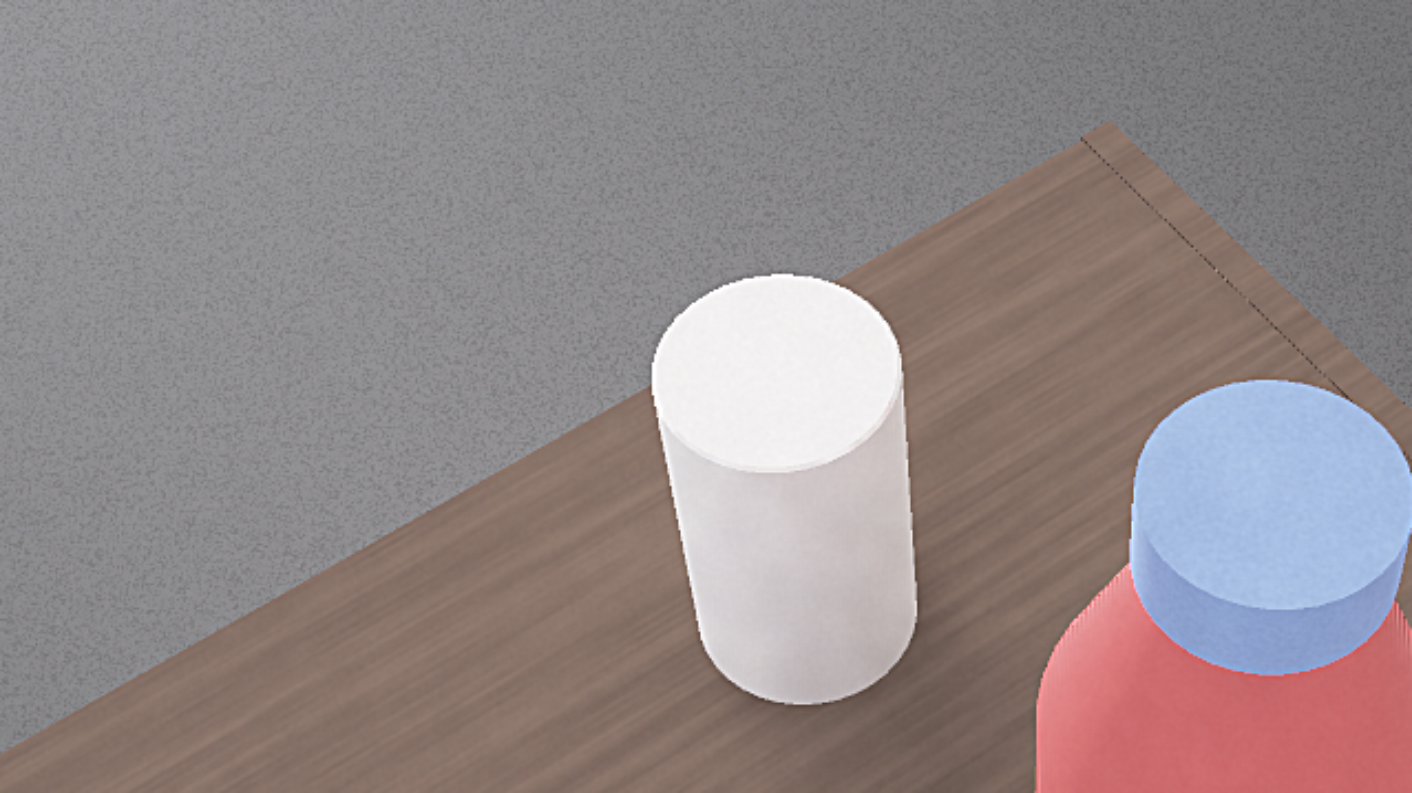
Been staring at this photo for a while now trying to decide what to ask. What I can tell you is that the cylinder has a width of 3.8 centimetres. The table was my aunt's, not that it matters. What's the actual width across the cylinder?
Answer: Measured across, the cylinder comes to 3.8 centimetres.
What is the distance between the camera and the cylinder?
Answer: The camera is separated from the cylinder by 41.3 centimetres.
